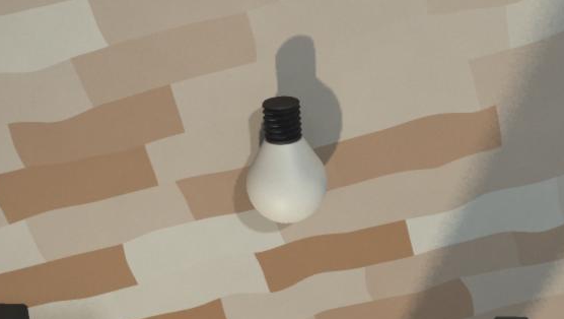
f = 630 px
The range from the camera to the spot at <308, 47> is 232 millimetres.
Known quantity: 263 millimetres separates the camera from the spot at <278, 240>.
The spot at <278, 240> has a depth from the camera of 263 millimetres.
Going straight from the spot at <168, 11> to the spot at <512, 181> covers 149 millimetres.
